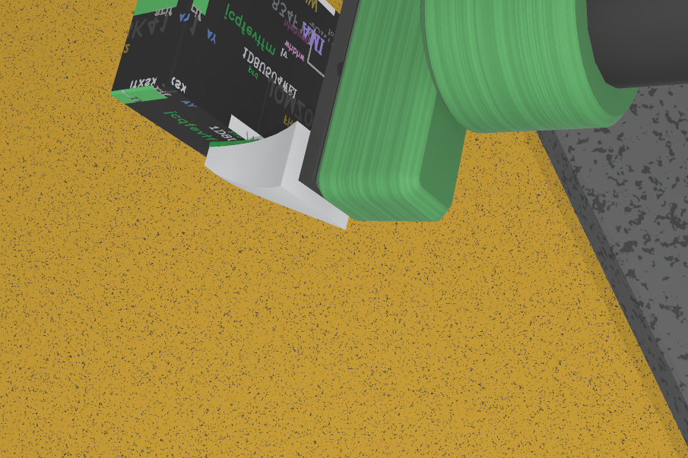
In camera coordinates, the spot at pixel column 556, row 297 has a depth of 1089 millimetres.
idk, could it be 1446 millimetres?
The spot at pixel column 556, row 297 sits 1089 millimetres from the camera.
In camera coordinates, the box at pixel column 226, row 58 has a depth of 313 millimetres.
